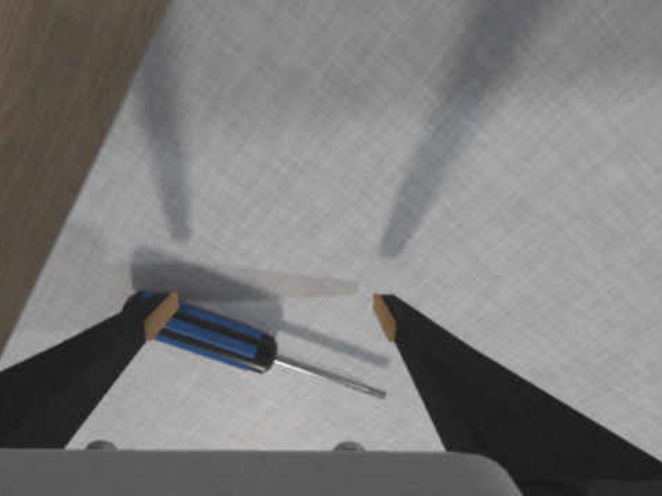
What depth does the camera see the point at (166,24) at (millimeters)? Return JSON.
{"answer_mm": 107}
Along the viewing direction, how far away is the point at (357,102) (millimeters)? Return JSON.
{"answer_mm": 122}
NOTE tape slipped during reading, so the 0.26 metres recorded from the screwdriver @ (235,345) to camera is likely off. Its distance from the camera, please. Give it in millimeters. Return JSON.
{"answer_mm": 144}
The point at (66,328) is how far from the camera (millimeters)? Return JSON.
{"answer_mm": 157}
